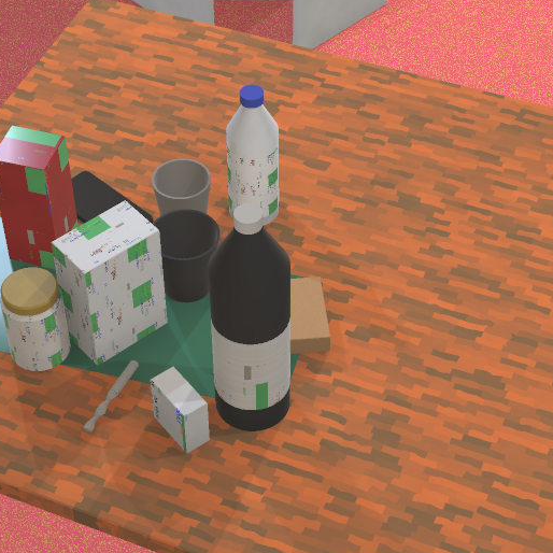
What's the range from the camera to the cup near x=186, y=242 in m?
about 1.83 m
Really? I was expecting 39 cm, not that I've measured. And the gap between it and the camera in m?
about 1.83 m
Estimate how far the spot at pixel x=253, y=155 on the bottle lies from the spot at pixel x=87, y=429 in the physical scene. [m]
about 0.41 m
